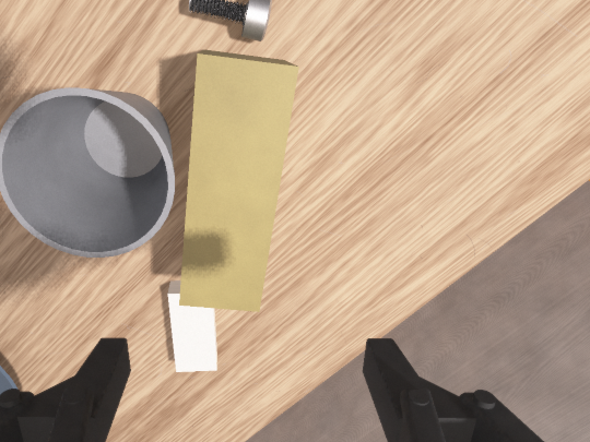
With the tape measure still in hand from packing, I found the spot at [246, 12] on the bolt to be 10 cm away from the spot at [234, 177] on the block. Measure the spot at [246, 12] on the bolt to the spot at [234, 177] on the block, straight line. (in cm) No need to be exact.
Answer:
10
